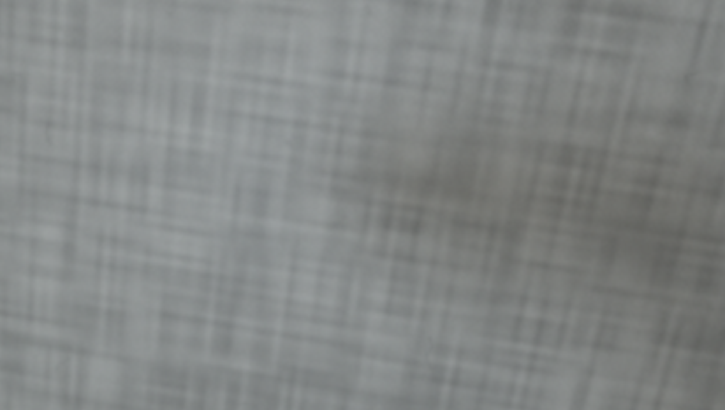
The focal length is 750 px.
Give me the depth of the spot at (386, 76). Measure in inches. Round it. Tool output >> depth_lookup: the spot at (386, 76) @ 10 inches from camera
10 inches
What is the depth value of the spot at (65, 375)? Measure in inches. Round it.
11 inches
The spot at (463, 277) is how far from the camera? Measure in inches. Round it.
10 inches
